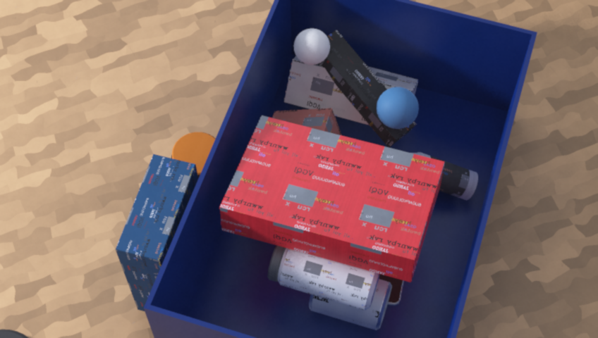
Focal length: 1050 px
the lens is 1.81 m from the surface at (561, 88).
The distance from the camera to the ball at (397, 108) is 1.61 m.
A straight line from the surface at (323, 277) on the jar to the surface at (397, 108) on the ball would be 0.3 m long.
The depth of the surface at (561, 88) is 1.81 m.
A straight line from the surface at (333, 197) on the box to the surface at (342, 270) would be 0.11 m long.
